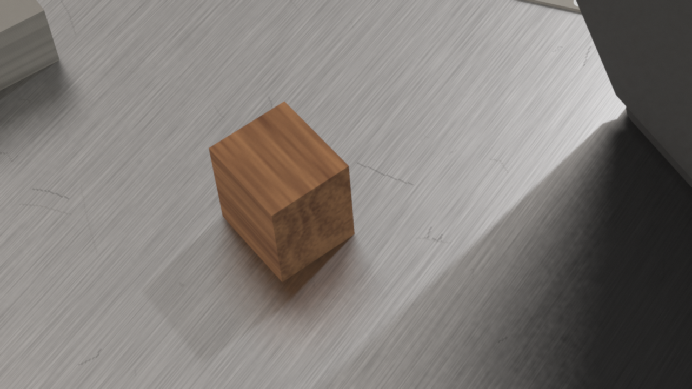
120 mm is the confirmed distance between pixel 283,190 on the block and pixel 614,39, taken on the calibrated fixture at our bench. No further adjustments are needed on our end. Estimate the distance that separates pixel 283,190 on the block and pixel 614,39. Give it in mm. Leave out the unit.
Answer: 120
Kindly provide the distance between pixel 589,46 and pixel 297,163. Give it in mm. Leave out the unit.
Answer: 144
